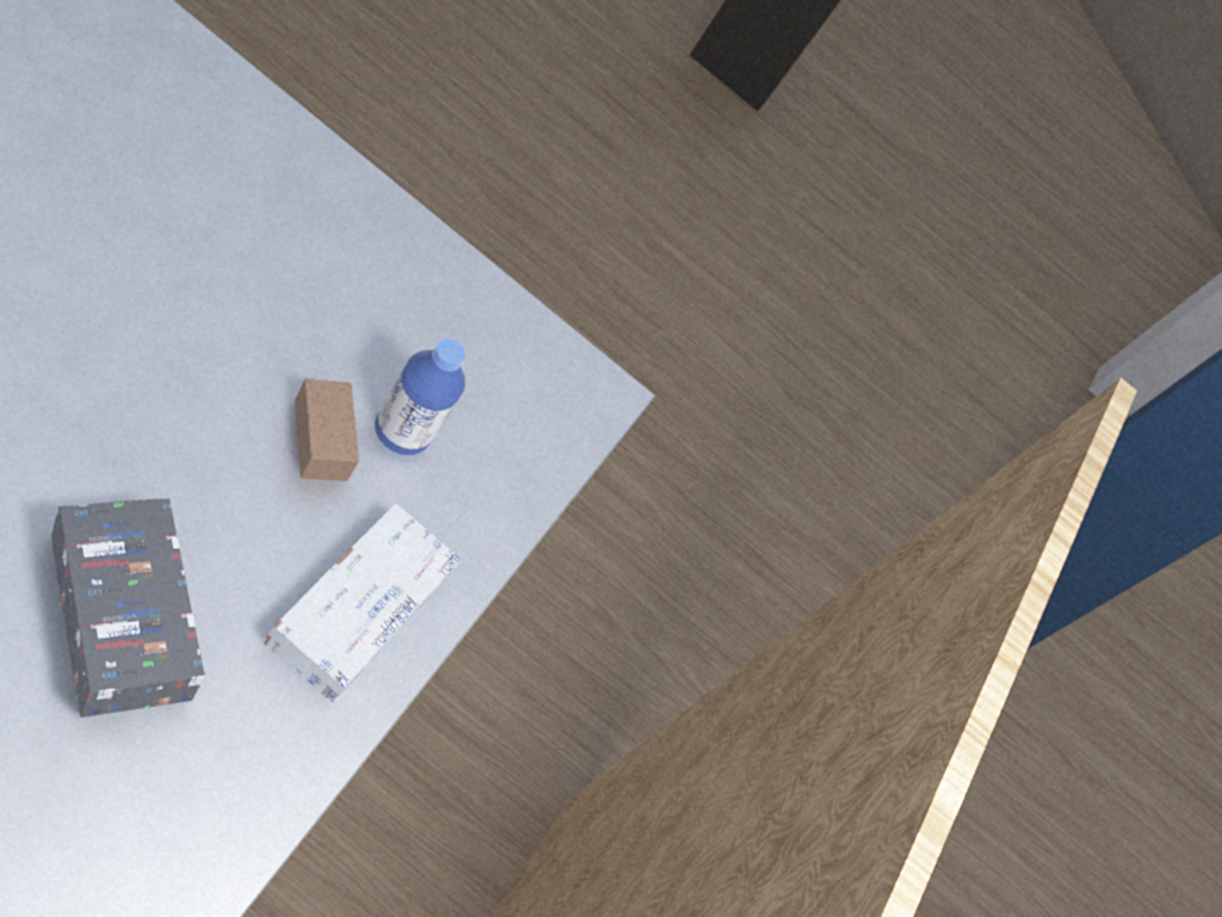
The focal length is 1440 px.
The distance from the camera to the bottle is 1.43 m.
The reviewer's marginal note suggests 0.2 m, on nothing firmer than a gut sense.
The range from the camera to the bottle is 1.43 m.
